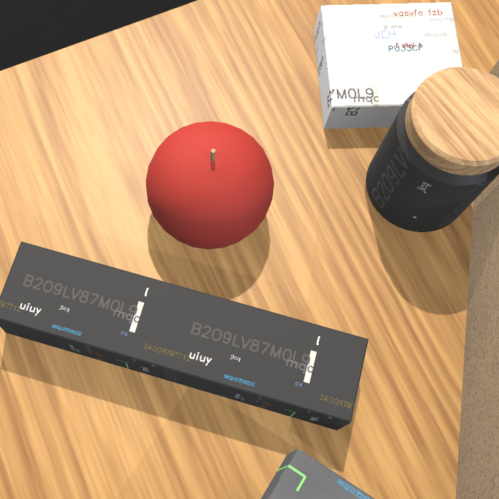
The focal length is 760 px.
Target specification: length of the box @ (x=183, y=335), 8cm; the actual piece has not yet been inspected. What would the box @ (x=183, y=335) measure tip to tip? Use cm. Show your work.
Distance from the camera ~ 41.1 cm
Opposite edges: (4, 285), (357, 386)
Span in pixels = sqrt((357 - 4)**2 + (386 - 285)**2) = 367 px
Actual span = distance from the camera * span in pixels / focal length = 41.1 * 367 / 760 = 19.8 cm
